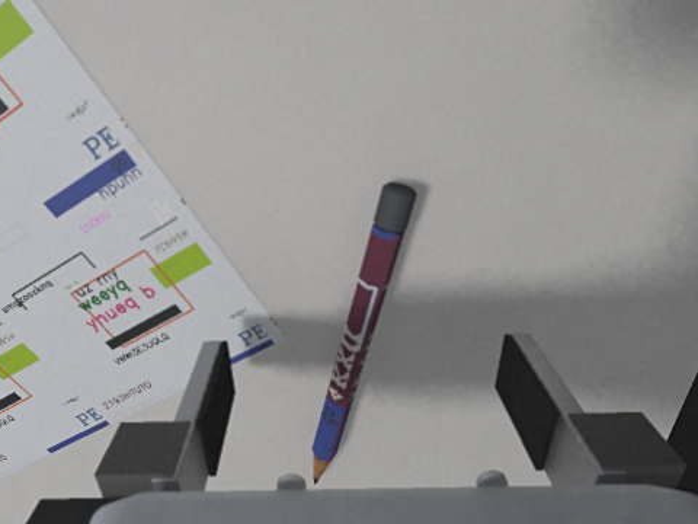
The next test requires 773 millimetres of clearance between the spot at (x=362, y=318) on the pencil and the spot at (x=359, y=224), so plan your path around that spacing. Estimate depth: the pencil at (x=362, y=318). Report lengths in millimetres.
about 125 millimetres

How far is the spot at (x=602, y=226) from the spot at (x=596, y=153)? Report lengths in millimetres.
about 21 millimetres

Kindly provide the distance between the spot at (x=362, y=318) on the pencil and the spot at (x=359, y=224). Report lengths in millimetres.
about 26 millimetres

